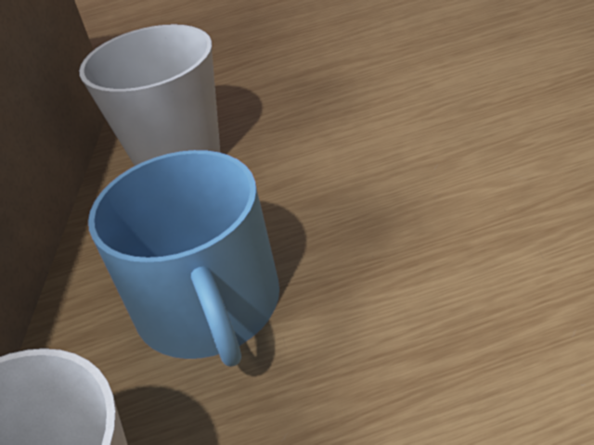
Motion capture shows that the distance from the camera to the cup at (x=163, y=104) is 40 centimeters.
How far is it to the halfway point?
20 centimeters

